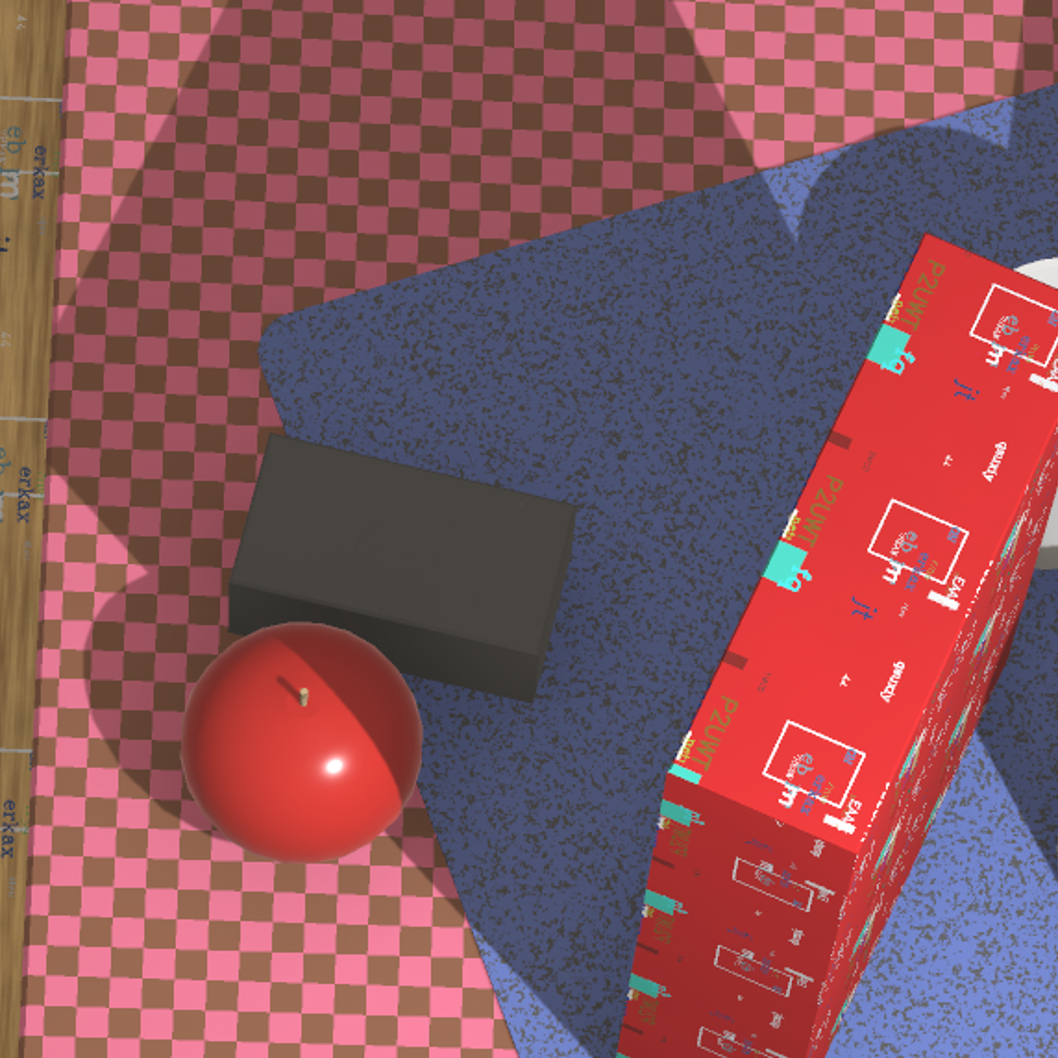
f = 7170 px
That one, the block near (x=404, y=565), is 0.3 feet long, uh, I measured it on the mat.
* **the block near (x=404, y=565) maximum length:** 0.3 feet
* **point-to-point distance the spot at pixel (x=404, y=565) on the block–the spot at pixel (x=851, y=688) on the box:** 0.9 feet
